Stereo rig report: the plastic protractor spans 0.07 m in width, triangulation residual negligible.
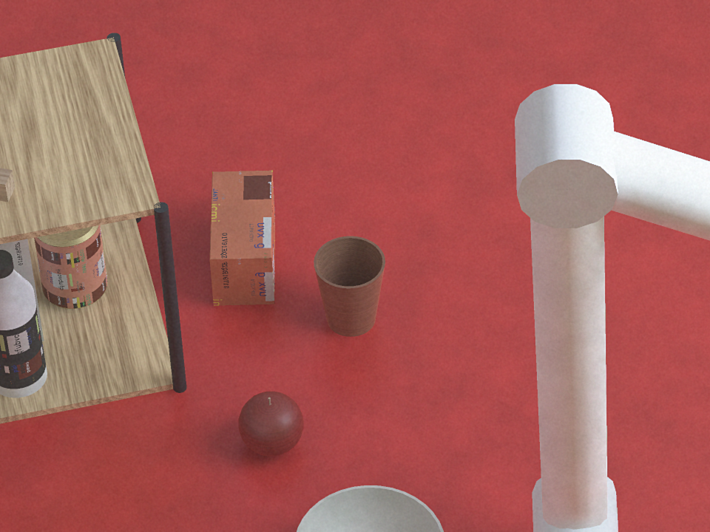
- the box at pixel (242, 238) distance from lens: 2.88 m
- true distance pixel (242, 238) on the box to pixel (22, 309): 0.28 m
